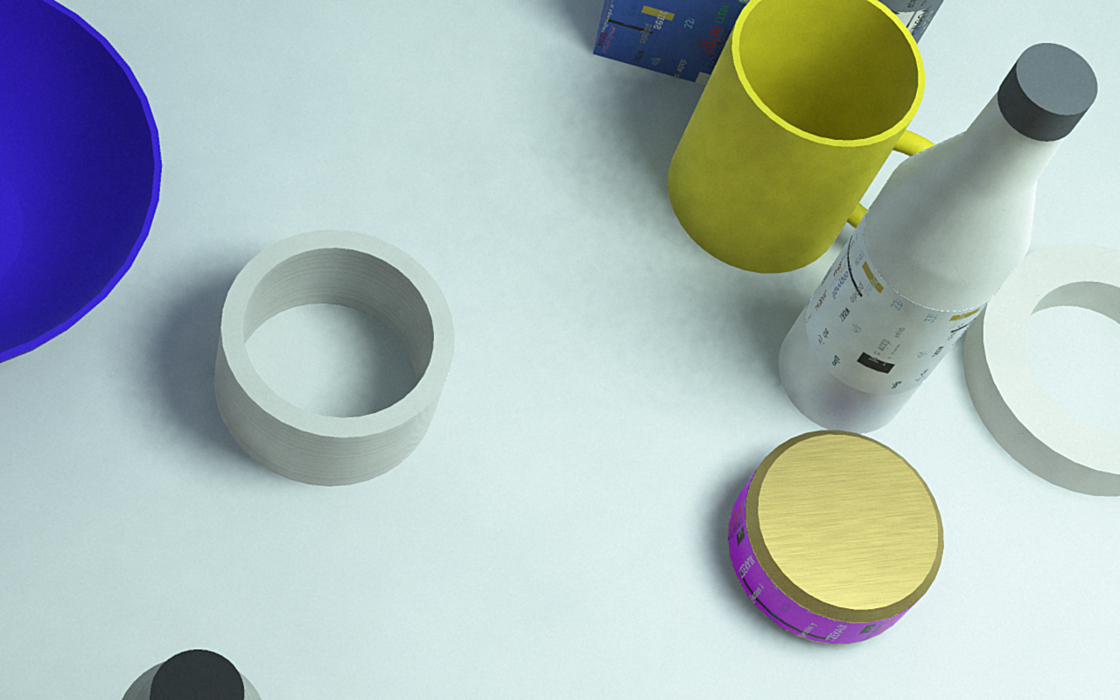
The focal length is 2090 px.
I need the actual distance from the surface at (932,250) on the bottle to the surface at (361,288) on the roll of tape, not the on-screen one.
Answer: Looks like 240mm.
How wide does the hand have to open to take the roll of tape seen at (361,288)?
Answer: I'd estimate 91mm.
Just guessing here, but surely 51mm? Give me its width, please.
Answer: Somewhere near 91mm.
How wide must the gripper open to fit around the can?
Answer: Probably around 88mm.
